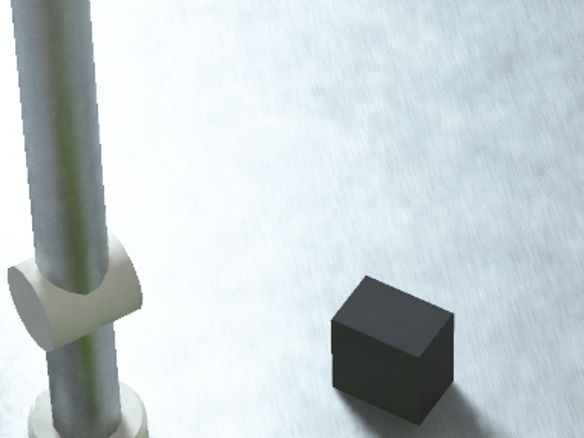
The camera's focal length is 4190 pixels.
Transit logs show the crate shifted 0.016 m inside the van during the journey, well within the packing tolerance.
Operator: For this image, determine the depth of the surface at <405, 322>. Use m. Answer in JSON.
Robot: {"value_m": 3.44}
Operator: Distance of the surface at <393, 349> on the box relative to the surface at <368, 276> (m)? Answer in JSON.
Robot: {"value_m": 0.08}
